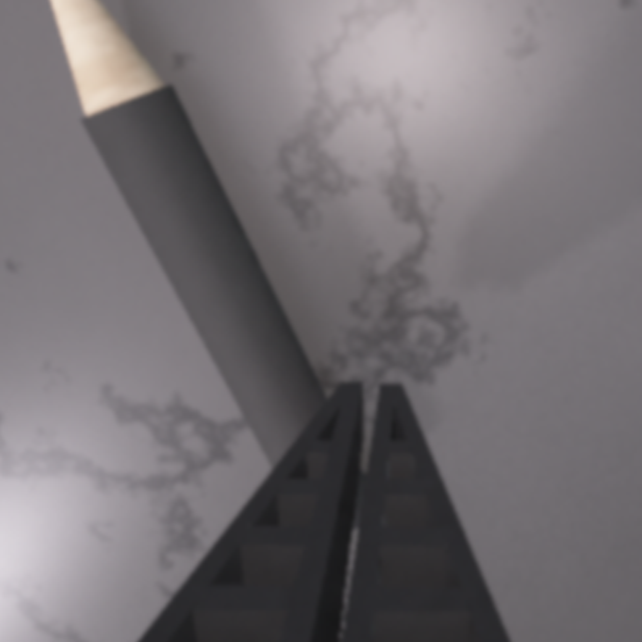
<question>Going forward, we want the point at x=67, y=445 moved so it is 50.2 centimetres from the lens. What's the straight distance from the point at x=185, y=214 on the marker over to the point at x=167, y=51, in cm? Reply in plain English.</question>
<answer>The direct distance between the point at x=185, y=214 on the marker and the point at x=167, y=51 works out to 3.4 centimetres.</answer>
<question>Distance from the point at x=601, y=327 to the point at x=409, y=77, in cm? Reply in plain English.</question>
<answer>A string stretched from the point at x=409, y=77 to the point at x=601, y=327 would measure 7.1 centimetres.</answer>
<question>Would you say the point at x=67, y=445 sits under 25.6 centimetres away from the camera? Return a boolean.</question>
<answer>True</answer>
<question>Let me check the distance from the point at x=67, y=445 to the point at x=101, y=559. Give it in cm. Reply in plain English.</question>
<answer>The point at x=67, y=445 and the point at x=101, y=559 are 3.6 centimetres apart.</answer>
